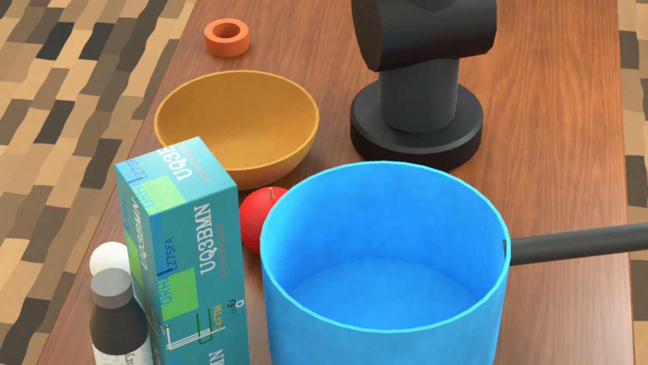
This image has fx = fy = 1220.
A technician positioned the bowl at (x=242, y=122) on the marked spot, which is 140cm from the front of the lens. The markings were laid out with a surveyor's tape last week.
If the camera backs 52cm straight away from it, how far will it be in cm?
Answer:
192cm.
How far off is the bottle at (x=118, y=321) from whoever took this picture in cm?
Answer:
Approximately 100.9cm.
